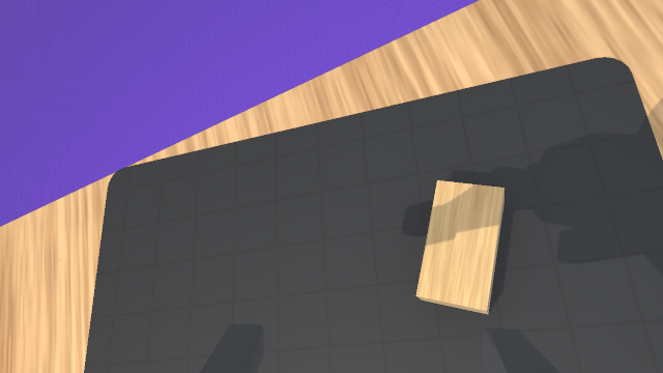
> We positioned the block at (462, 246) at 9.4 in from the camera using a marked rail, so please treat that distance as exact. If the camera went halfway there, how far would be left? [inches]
4.7 in
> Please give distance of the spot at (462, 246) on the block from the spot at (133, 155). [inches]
51.1 in
